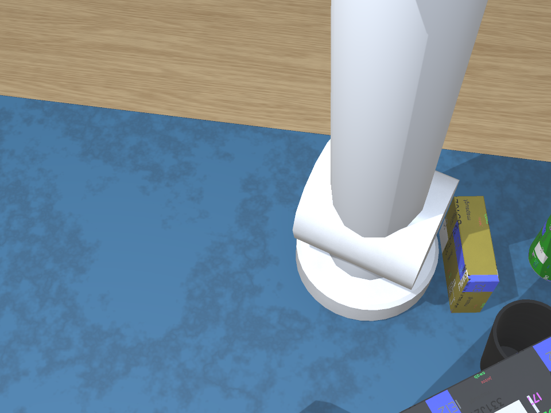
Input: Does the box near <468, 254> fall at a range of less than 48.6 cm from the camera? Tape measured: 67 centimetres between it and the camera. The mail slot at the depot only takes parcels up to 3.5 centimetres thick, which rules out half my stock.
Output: no
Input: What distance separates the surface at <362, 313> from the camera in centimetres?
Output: 69.7
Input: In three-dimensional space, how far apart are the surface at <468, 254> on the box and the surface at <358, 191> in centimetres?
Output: 17.7
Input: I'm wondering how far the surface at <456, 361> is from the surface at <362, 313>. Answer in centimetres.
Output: 9.8
